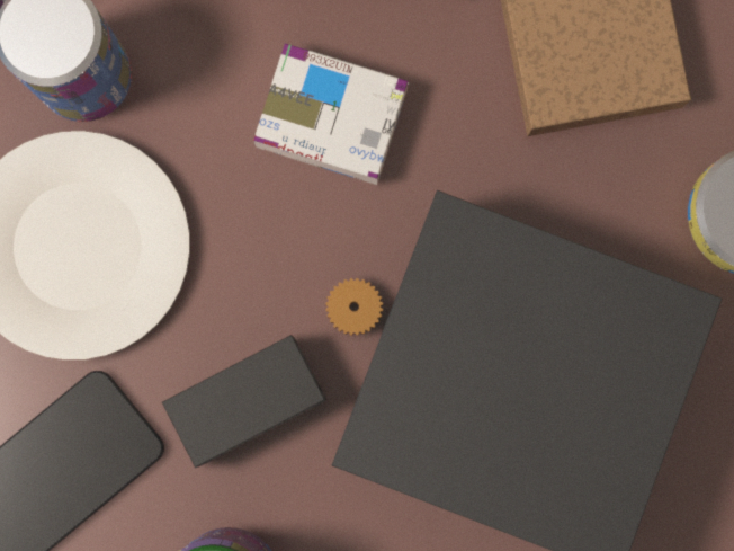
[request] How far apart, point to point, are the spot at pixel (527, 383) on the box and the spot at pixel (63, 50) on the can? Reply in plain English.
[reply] Going straight from the spot at pixel (527, 383) on the box to the spot at pixel (63, 50) on the can covers 35.2cm.
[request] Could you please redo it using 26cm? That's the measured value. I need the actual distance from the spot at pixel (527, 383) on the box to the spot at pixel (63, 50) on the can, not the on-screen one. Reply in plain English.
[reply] Taking depth into account, the spot at pixel (527, 383) on the box and the spot at pixel (63, 50) on the can are 26cm apart.
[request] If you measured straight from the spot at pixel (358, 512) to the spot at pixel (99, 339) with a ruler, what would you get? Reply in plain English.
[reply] The direct distance between the spot at pixel (358, 512) and the spot at pixel (99, 339) works out to 15.5cm.
